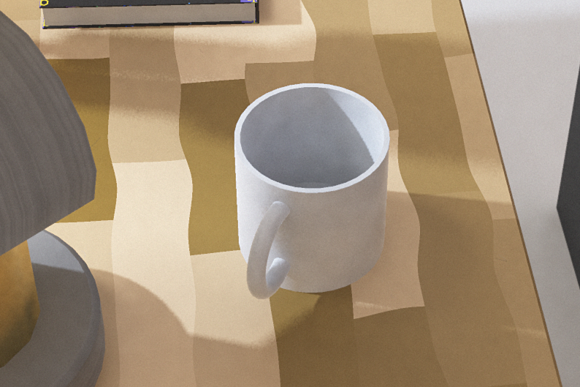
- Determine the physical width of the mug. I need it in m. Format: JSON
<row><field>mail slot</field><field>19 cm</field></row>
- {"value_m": 0.08}
